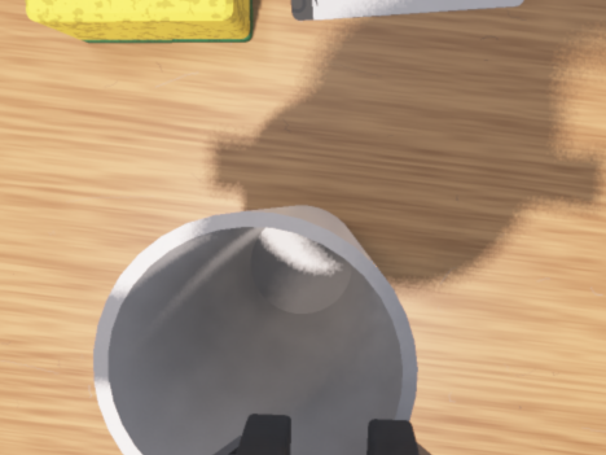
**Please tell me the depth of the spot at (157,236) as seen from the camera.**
0.215 metres

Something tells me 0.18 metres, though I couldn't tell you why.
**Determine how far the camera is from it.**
0.215 metres

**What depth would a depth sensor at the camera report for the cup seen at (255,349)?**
0.175 metres

